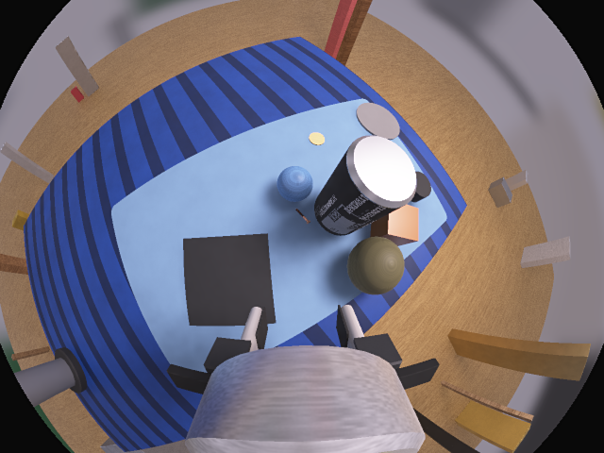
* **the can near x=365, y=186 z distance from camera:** 13.5 centimeters
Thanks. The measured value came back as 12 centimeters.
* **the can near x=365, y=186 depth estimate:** 12 centimeters
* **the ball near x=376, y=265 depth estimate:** 16.5 centimeters
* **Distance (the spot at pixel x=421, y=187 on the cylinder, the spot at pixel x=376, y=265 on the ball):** 14.8 centimeters
